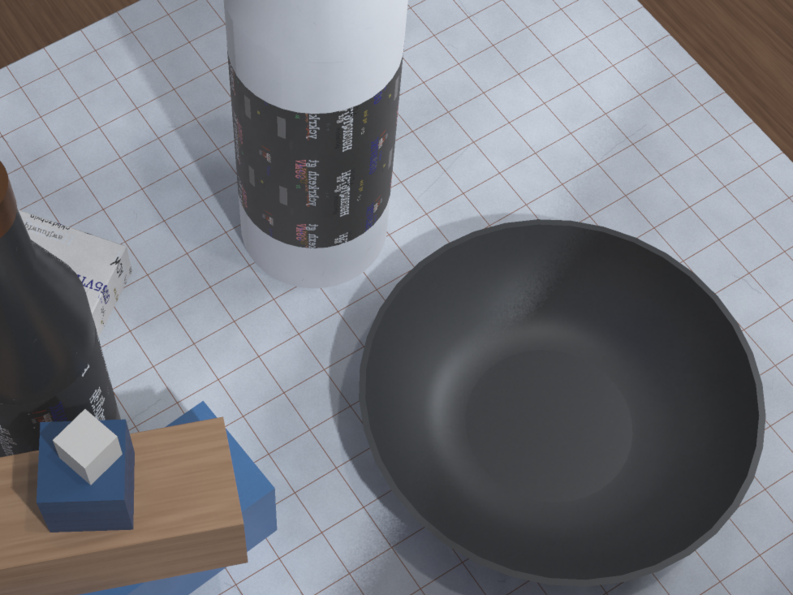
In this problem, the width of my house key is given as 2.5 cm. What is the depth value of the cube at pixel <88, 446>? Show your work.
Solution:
True size ≈ 2.2 cm
Edges: (67, 426), (108, 467)
Size in the image = √((108 − 67)² + (467 − 426)²) = 58 px
Focal length ≈ 1470 px
Depth = focal length × true size / size in the image = 1470 × 2.2 / 58 = 55.8 cm
